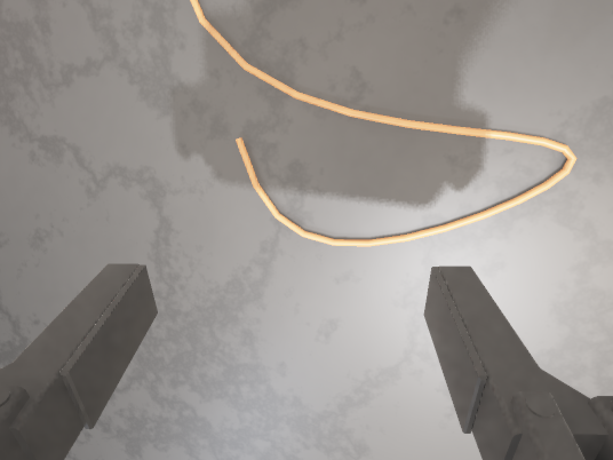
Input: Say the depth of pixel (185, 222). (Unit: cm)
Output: It's about 21.4 cm away.
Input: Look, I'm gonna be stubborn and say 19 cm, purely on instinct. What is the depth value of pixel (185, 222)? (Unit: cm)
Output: Estimated at 21.4 cm.
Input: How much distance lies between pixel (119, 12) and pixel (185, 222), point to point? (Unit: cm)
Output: 11.1 cm or so.
